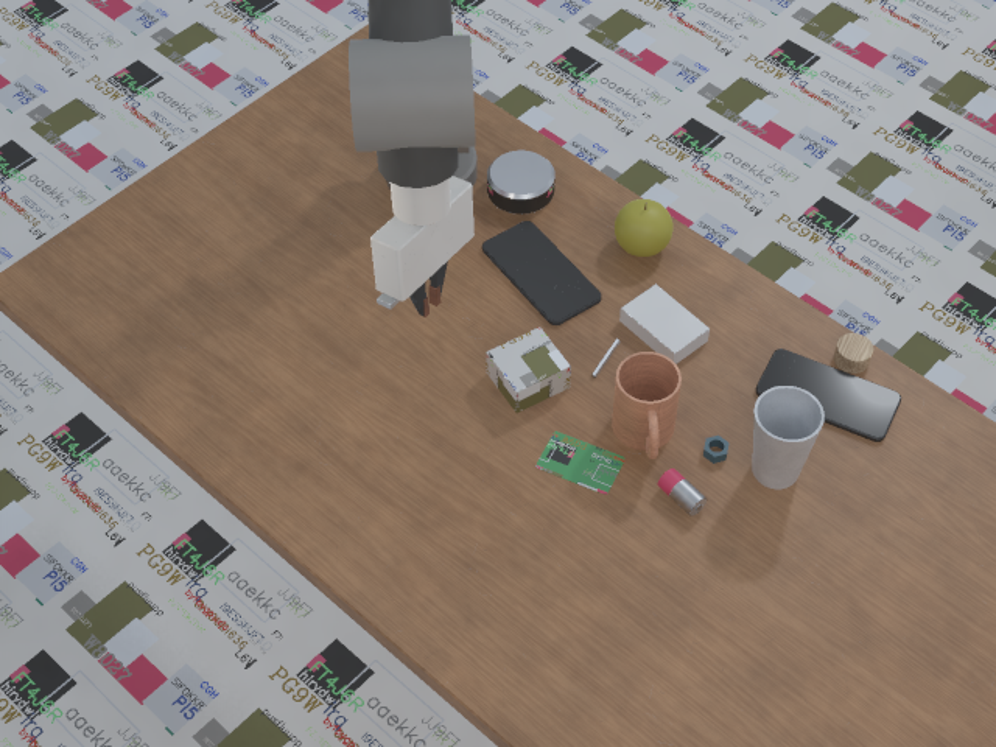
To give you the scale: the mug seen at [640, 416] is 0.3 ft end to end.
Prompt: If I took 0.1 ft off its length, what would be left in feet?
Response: 0.2 ft

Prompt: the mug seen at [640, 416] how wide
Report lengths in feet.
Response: 0.2 ft

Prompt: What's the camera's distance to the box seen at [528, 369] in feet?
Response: 4.7 ft

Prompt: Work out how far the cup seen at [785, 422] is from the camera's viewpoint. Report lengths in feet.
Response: 4.6 ft

